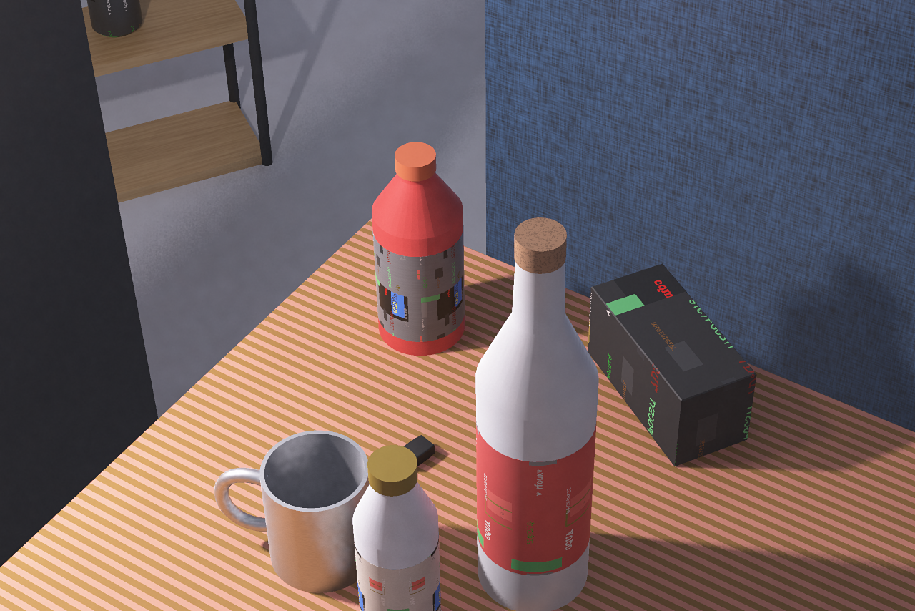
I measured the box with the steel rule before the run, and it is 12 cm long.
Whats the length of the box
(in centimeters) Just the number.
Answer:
12
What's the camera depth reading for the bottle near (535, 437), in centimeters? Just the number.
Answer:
83.6
